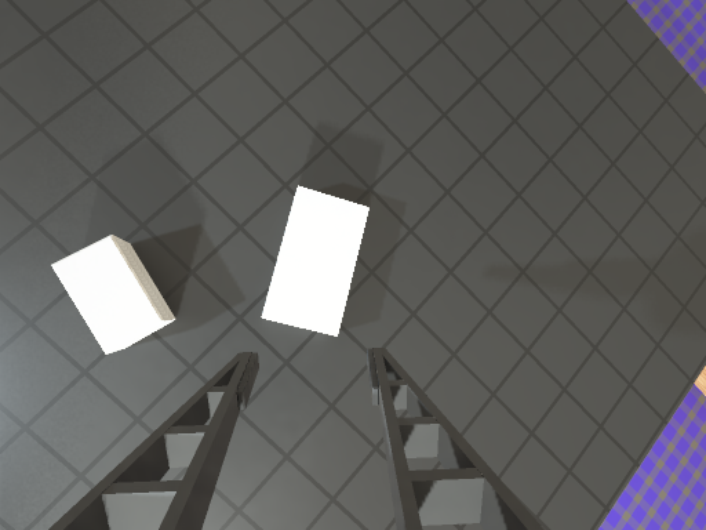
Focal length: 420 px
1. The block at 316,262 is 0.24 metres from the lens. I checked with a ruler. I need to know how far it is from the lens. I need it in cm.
24cm
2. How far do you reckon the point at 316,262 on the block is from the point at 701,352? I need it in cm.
30.3cm
